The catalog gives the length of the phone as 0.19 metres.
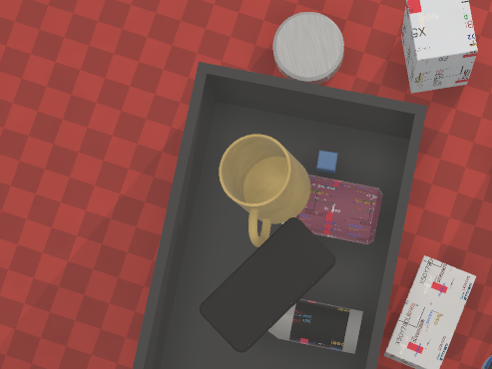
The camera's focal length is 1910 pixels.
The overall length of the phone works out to 0.19 metres.
